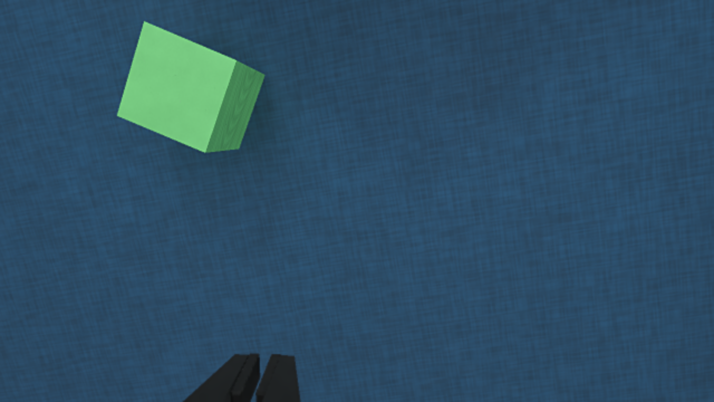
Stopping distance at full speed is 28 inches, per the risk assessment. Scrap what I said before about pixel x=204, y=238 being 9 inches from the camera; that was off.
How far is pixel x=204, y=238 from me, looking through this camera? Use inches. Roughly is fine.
8
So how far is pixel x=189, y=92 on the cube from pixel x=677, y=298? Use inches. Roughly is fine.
10
